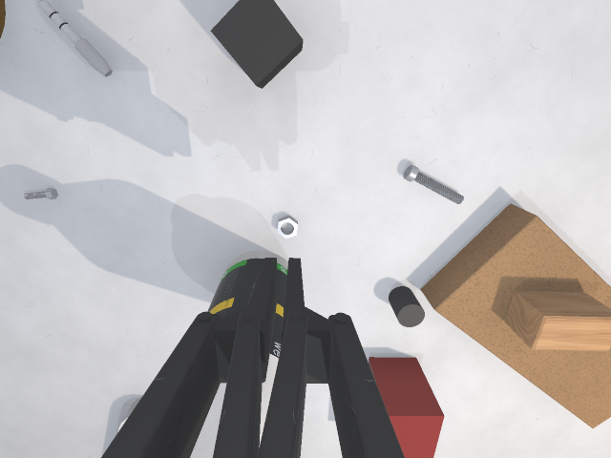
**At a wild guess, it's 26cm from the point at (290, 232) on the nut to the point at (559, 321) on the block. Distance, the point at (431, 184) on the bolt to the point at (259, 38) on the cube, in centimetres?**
16.2cm

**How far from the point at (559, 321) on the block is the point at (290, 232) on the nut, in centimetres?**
20.8cm

